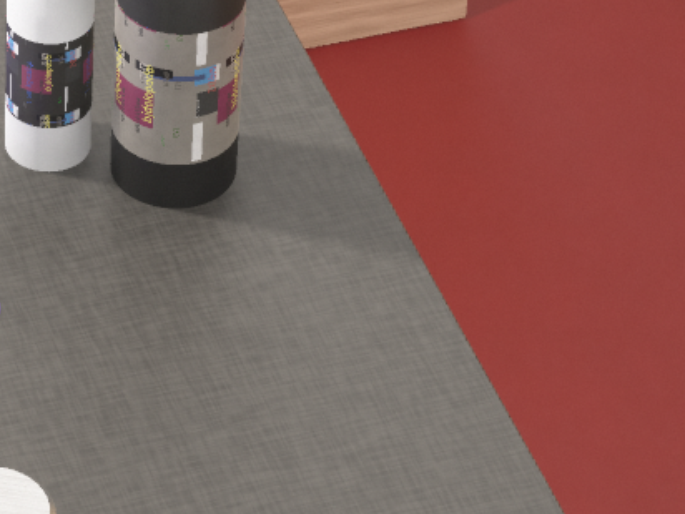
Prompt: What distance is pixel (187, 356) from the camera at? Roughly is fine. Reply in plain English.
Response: The distance from the camera to pixel (187, 356) is 9 ft.

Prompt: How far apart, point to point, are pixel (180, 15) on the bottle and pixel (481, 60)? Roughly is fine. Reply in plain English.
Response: Straight-line distance, pixel (180, 15) on the bottle to pixel (481, 60): 5 ft.

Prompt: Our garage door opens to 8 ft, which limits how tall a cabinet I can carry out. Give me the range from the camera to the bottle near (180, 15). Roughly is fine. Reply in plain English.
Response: The bottle near (180, 15) has a depth from the camera of 9 ft.

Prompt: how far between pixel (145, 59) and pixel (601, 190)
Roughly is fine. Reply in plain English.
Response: A straight line from pixel (145, 59) to pixel (601, 190) would be 5 ft long.

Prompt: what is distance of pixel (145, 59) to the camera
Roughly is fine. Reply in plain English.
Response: The depth of pixel (145, 59) is 10 ft.

